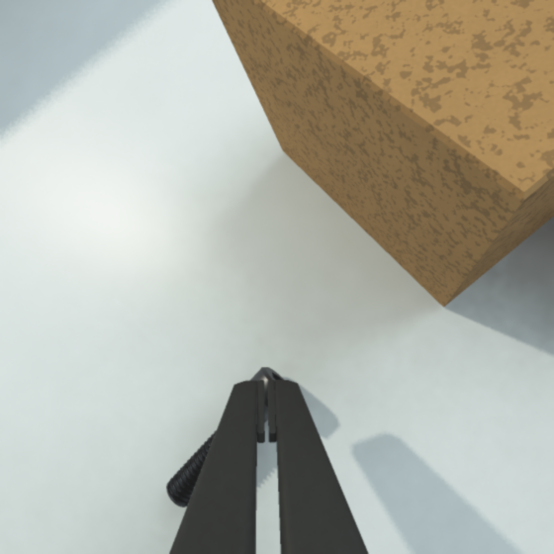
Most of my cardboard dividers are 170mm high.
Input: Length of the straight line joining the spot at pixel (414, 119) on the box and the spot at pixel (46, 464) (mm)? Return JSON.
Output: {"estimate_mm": 205}
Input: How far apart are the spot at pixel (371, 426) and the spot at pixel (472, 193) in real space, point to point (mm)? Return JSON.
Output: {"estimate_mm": 98}
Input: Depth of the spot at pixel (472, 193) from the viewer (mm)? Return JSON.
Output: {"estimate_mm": 64}
